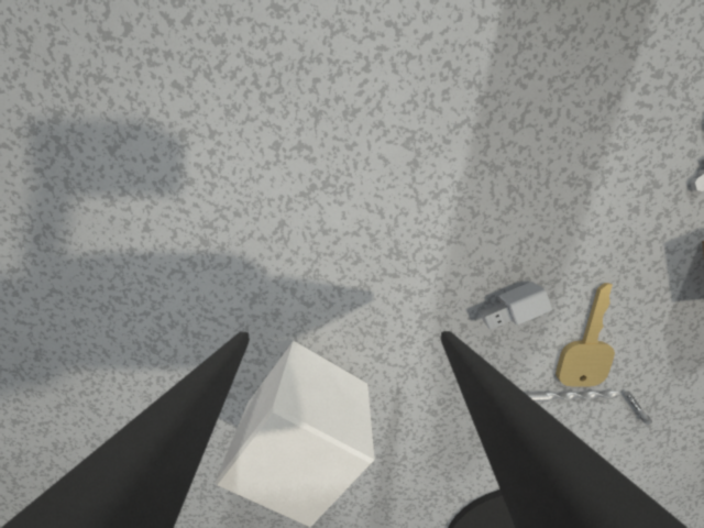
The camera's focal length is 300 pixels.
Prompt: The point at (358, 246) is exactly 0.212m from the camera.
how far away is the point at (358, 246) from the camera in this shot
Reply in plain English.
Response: 0.212m from the camera.

